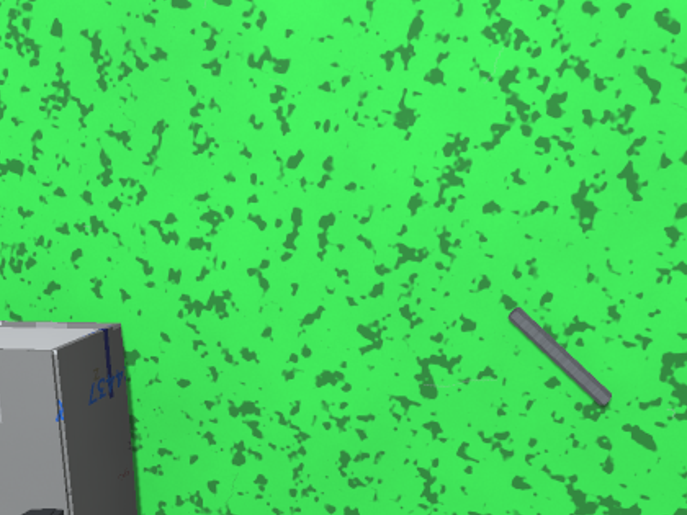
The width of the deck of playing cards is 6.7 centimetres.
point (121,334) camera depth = 21.6 centimetres
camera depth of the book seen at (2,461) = 19.2 centimetres
